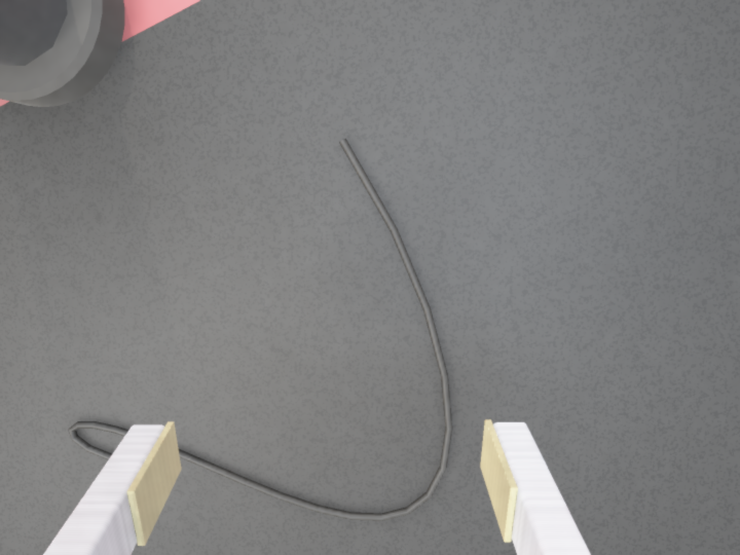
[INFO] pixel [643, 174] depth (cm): 23.1
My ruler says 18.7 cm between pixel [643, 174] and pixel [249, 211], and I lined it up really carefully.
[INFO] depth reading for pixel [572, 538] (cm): 11.4
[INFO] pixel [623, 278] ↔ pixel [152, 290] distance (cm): 23.4
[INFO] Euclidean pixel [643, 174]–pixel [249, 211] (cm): 18.7
